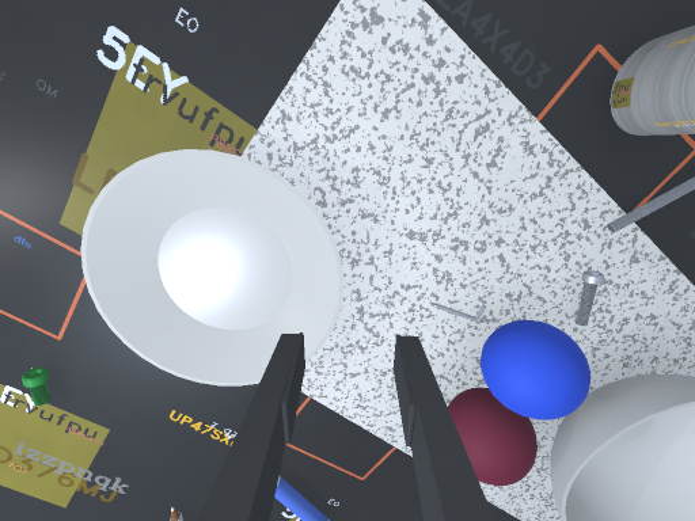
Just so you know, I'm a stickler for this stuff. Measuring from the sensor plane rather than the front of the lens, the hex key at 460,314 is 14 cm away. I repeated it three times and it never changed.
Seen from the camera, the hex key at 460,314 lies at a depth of 14 cm.
